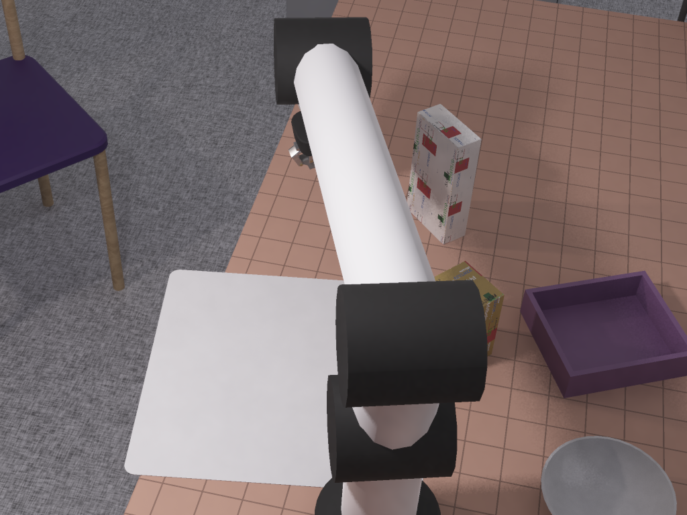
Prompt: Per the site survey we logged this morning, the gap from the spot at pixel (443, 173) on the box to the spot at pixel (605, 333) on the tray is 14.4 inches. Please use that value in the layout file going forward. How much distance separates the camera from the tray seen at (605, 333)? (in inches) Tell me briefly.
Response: It's 65.8 inches away.

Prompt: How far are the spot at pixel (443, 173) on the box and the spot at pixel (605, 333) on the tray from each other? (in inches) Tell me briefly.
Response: 14.4 inches

